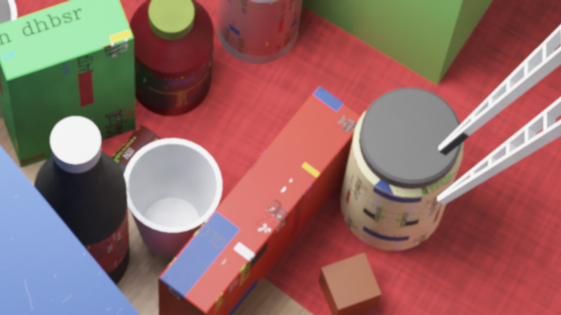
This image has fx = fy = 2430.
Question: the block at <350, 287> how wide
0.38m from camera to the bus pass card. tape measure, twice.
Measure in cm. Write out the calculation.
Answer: Distance ≈ 165.4 cm
Edge pixels: (324, 296), (374, 278)
Size in pixels = √((374 - 324)² + (296 - 278)²) = 53 px
Physical size = distance · size in pixels / focal length = 165.4 · 53 / 2430 = 3.6 cm
